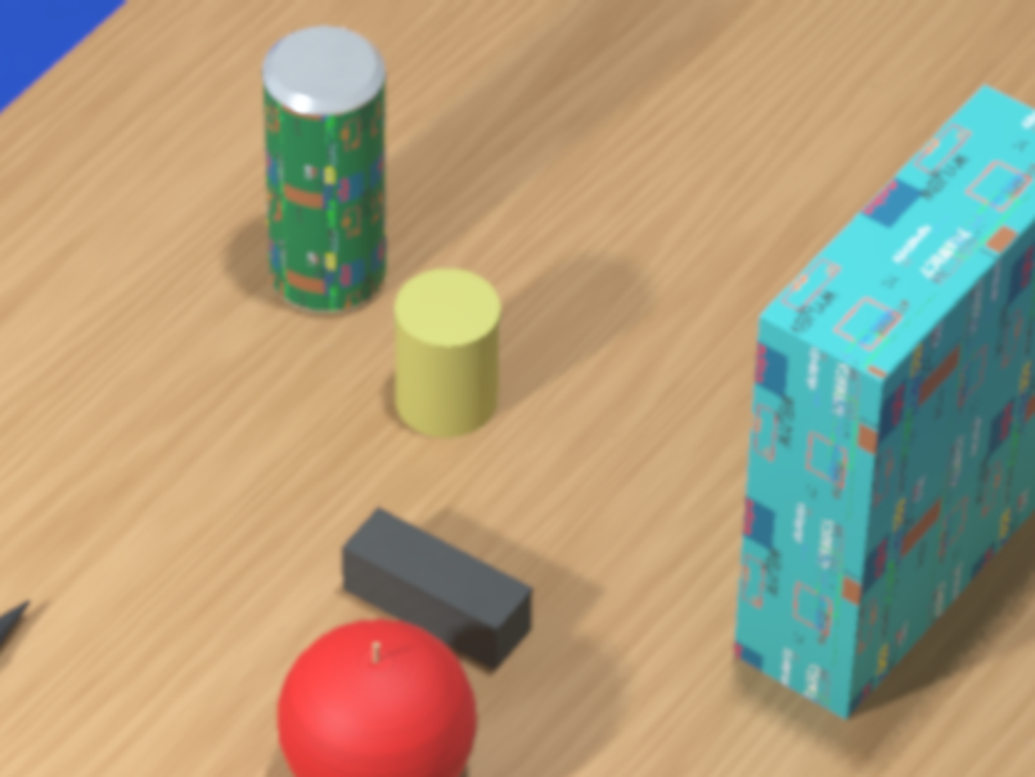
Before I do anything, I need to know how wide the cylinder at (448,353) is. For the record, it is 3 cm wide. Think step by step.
Real size ≈ 3.0 cm (given)
So the width is 3.0 cm.
